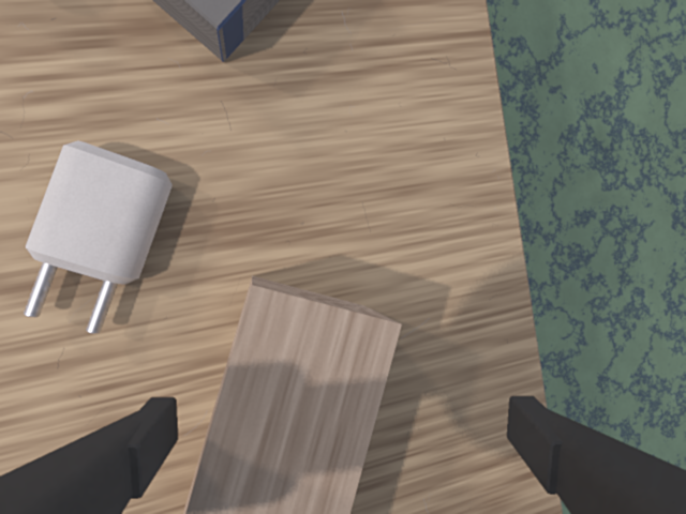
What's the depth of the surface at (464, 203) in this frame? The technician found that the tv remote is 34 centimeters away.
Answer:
The camera is 17 centimeters from the surface at (464, 203).
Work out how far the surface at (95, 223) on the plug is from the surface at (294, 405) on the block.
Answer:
roughly 8 centimeters
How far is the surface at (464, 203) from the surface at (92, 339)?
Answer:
Roughly 15 centimeters.
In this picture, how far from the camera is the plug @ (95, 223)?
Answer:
Roughly 13 centimeters.
